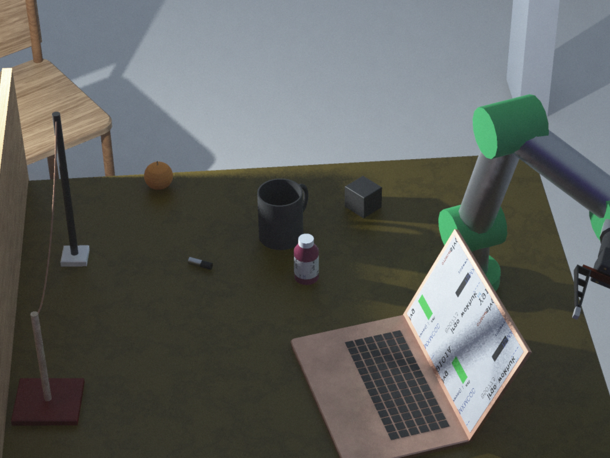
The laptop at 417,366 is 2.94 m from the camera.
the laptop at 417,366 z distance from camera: 2.94 m
